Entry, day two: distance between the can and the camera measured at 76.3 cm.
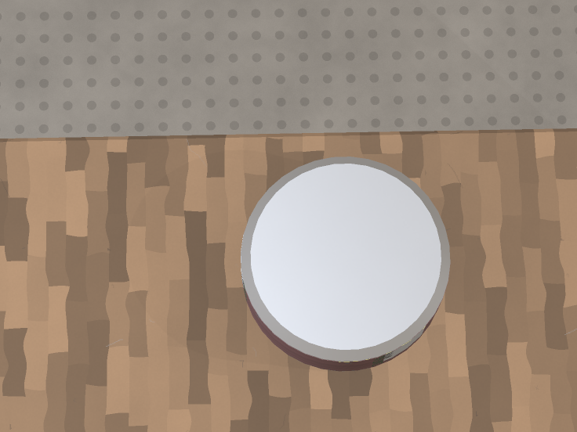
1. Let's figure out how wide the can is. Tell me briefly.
8.4 cm
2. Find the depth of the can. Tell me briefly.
76.3 cm, as you mentioned.
